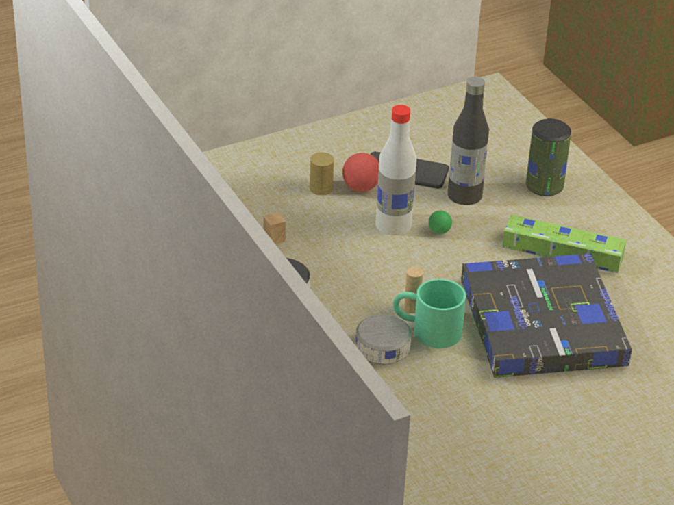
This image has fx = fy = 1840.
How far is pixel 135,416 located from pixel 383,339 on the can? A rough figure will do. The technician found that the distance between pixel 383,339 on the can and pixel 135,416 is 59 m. I think there's been a mix-up: it looks like 0.4 m, not 59 m.
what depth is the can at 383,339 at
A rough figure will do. 2.8 m
